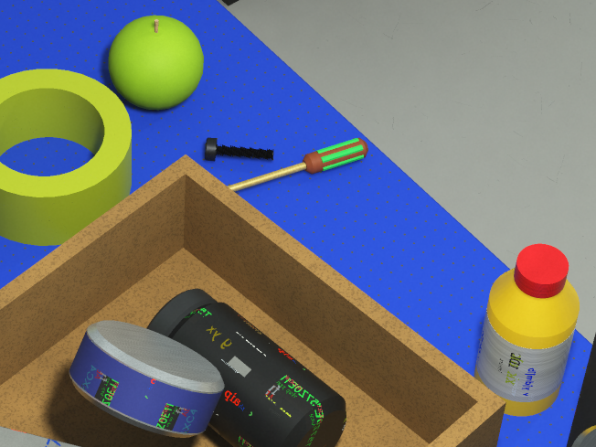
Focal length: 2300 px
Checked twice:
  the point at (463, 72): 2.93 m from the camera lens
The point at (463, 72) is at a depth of 2.93 m.
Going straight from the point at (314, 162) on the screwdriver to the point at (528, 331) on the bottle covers 0.25 m.
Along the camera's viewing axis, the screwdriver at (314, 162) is 1.64 m out.
